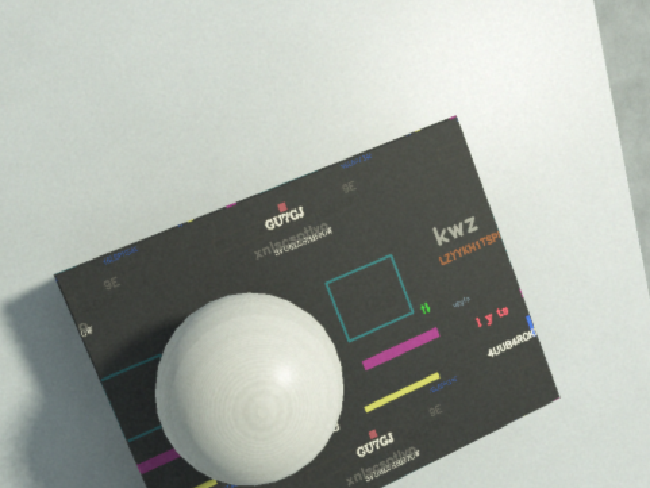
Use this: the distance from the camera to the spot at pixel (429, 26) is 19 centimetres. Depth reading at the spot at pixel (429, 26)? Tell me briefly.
19 centimetres, as you mentioned.

